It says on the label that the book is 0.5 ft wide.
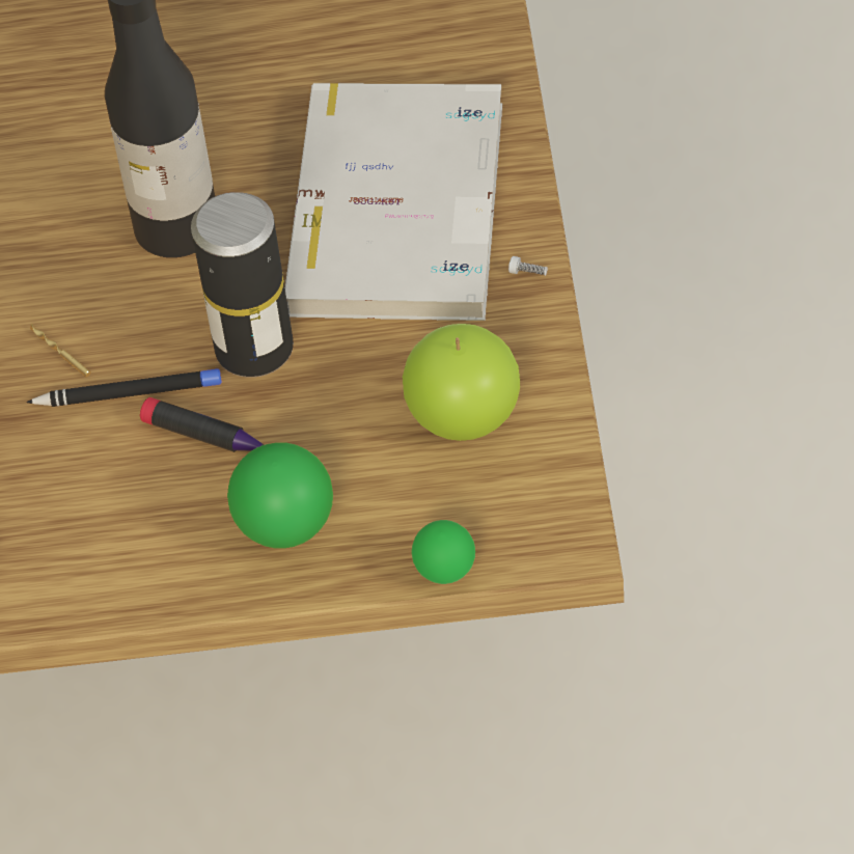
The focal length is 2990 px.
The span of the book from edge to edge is 0.5 ft.
